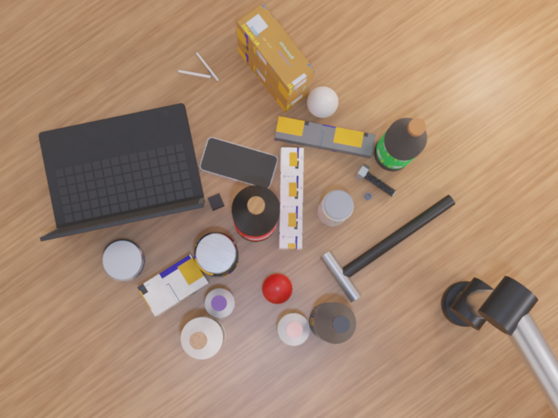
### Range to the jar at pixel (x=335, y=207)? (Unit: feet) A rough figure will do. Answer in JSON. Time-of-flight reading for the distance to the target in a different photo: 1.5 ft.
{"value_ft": 6}

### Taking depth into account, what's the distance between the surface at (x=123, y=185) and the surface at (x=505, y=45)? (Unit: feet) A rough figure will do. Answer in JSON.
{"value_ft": 3}

